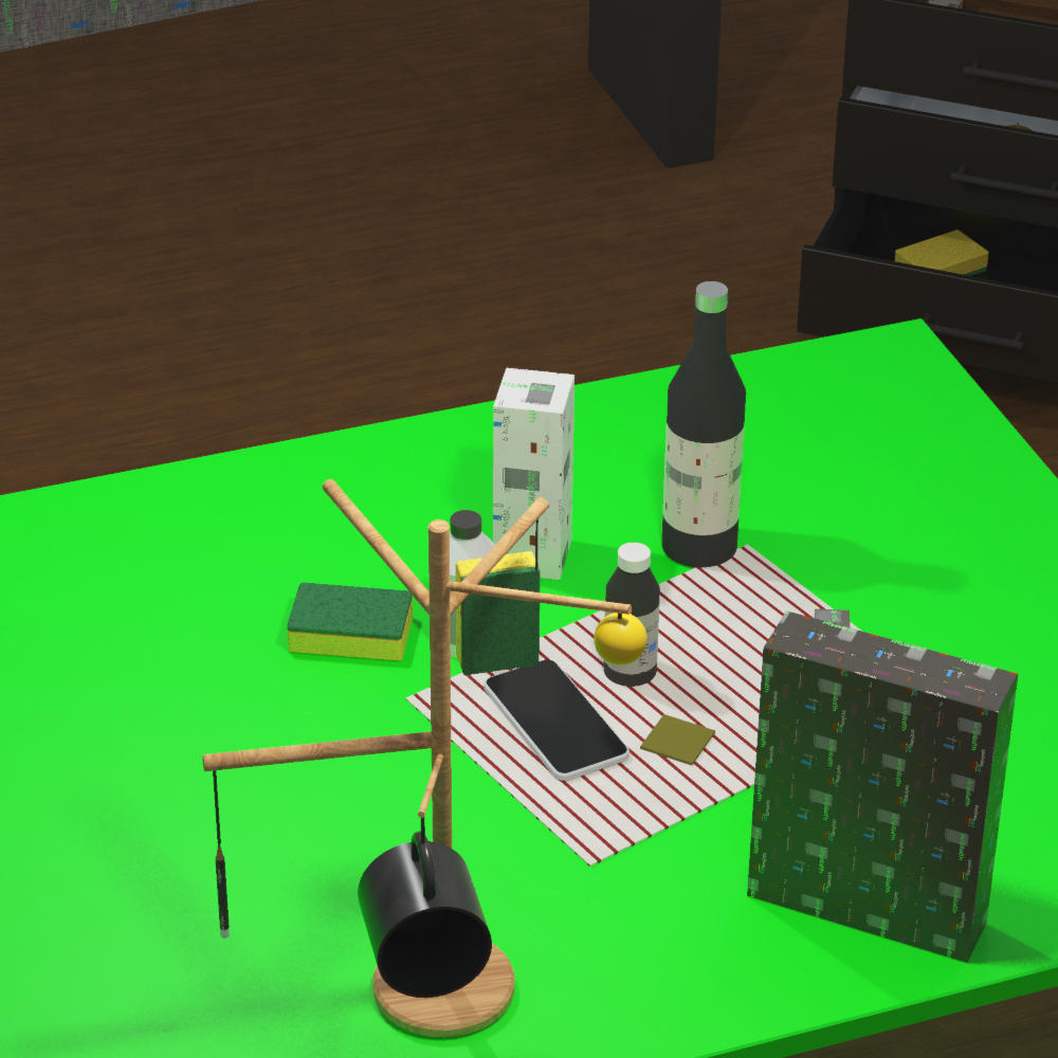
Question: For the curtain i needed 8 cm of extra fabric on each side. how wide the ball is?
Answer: 4 cm

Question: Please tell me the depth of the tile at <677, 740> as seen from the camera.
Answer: 291 cm

